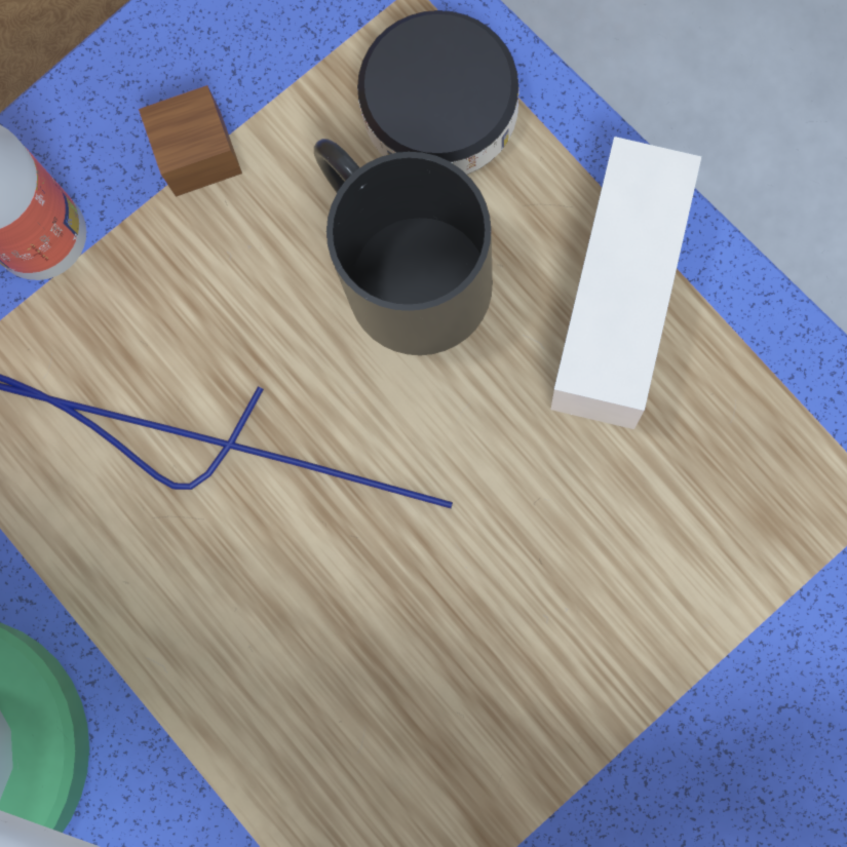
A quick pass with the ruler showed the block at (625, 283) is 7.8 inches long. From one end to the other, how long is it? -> 7.8 inches.
